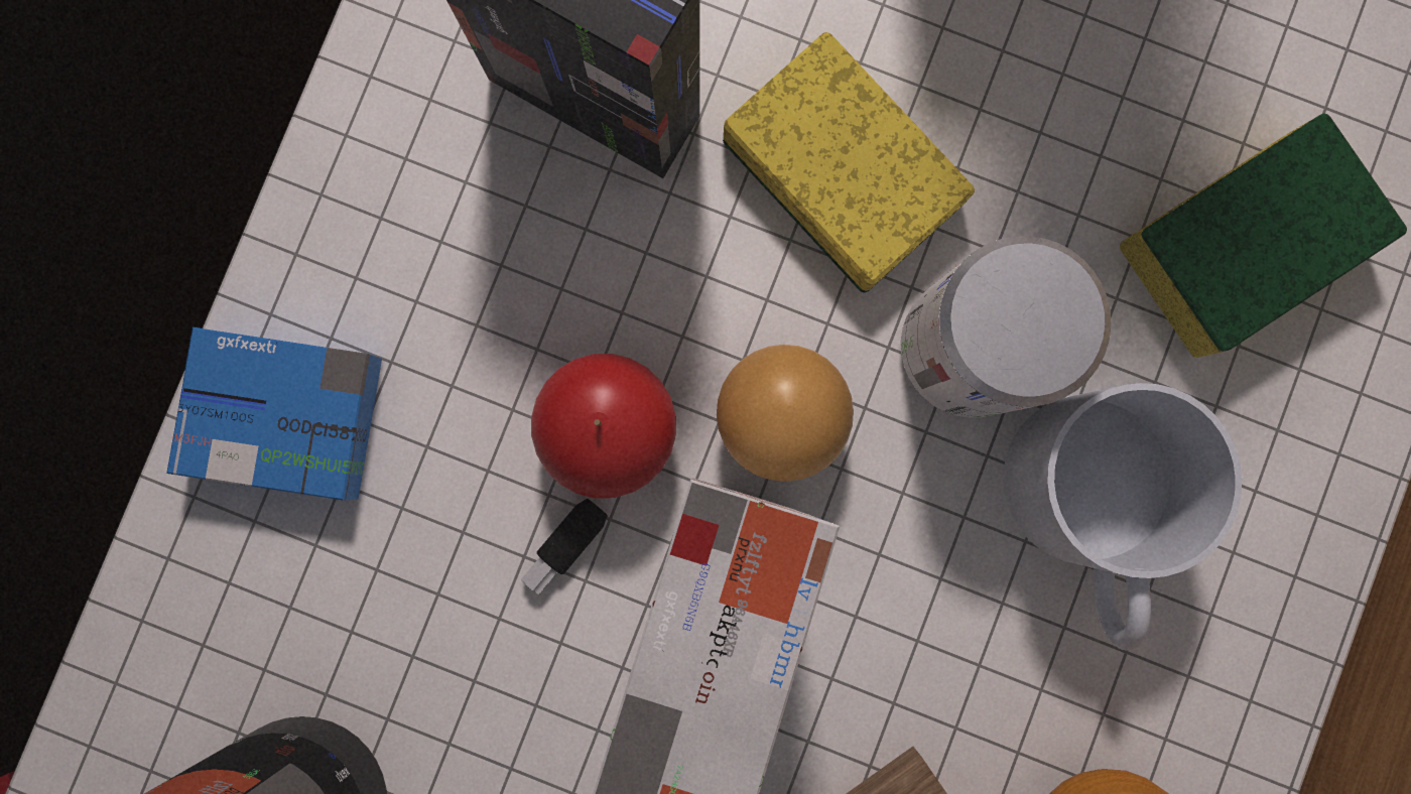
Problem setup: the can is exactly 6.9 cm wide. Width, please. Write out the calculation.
Actual size ≈ 6.9 cm (from the question)
No estimate is needed, so the answer is 6.9 cm.
